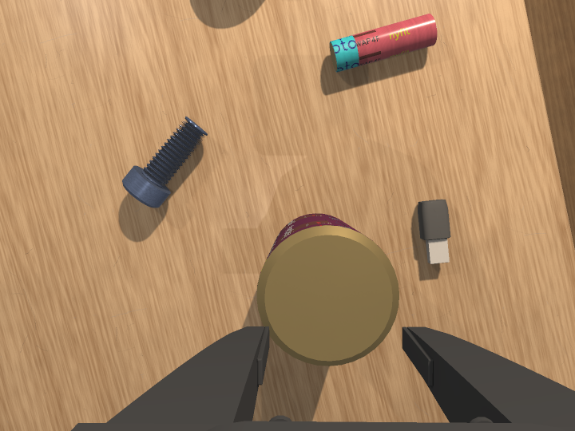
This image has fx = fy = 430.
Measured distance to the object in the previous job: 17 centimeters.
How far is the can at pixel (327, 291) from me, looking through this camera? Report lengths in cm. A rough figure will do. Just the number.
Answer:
19
